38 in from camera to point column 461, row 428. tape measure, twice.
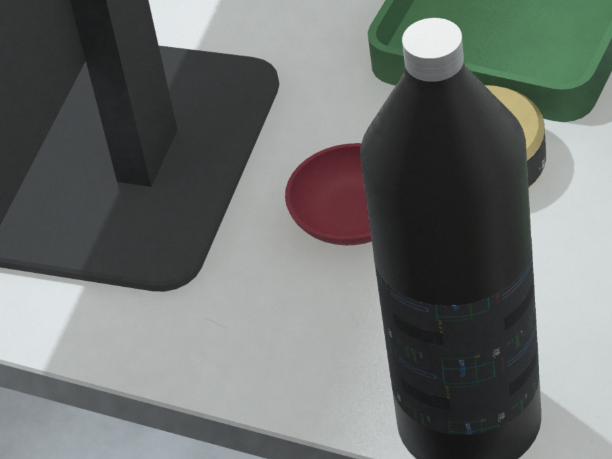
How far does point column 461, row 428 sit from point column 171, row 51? about 13.1 in
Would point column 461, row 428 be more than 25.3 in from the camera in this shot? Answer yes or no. yes
